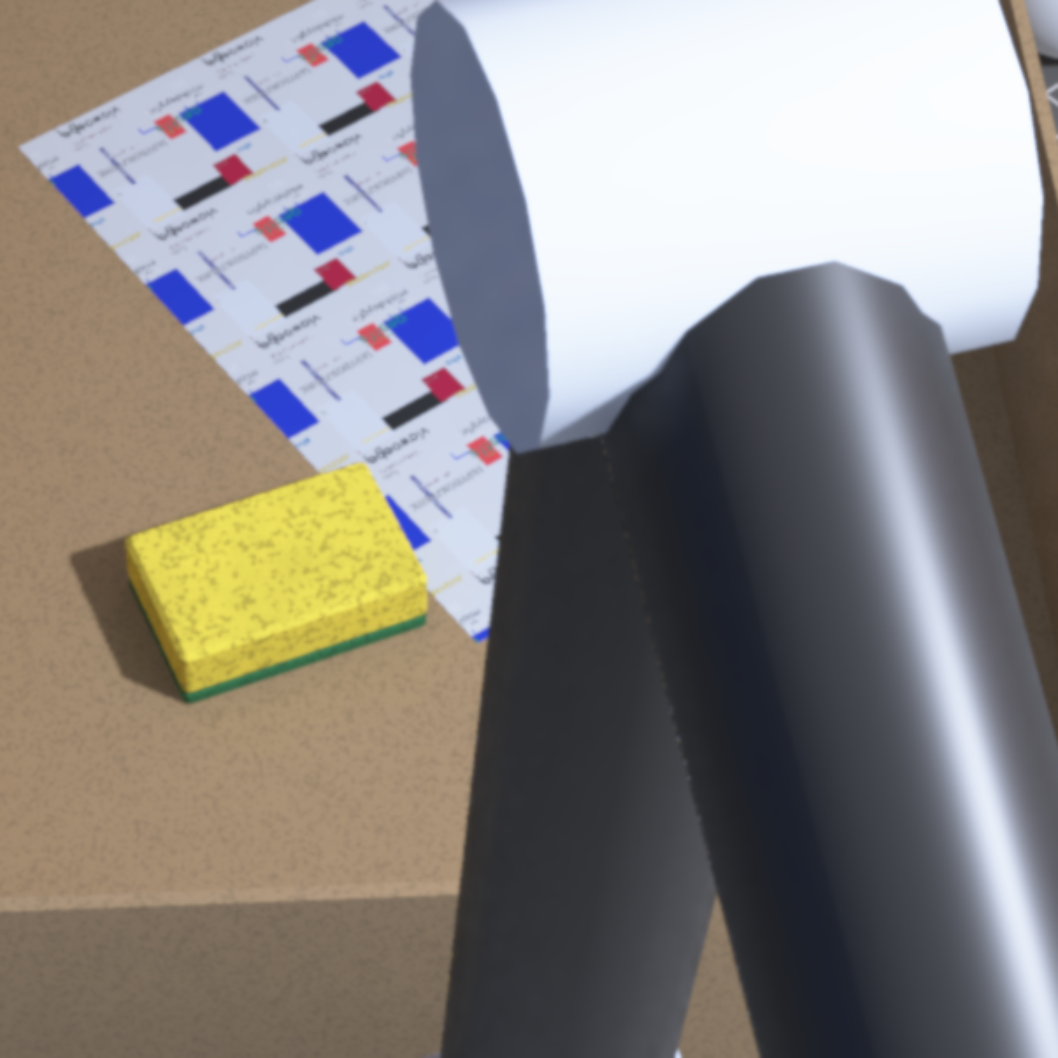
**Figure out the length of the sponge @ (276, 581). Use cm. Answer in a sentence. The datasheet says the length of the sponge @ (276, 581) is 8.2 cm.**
Along its longest axis, the sponge @ (276, 581) measures 8.2 cm.

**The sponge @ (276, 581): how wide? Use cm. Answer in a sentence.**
The width across the sponge @ (276, 581) works out to 5.5 cm.

